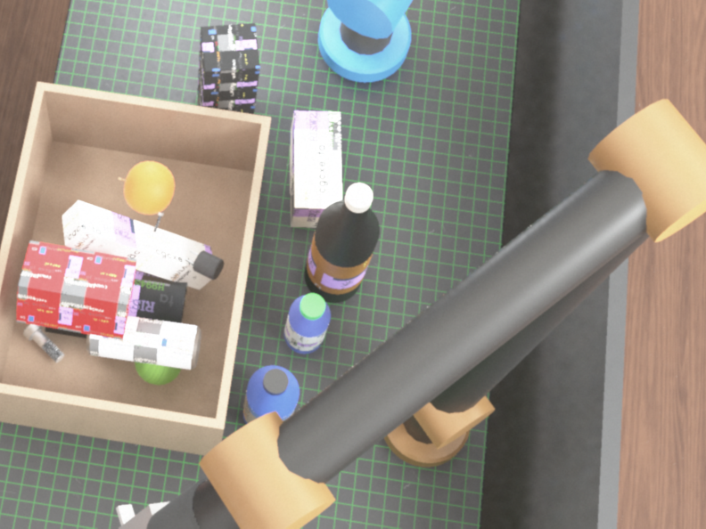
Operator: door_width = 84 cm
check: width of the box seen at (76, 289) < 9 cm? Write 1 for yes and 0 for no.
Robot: 0
